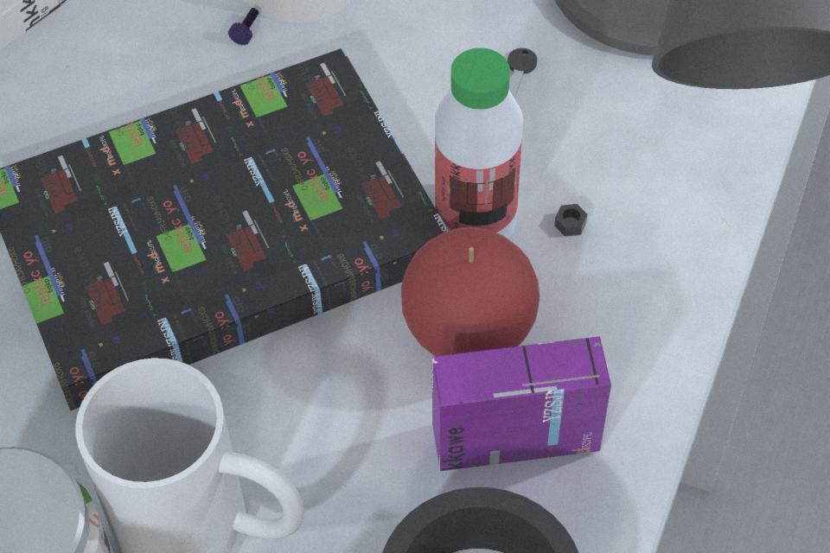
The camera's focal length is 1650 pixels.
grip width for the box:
9 centimeters.
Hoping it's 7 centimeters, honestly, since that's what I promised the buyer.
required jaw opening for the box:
9 centimeters.
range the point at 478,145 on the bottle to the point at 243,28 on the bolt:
22 centimeters.
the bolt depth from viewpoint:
101 centimeters.
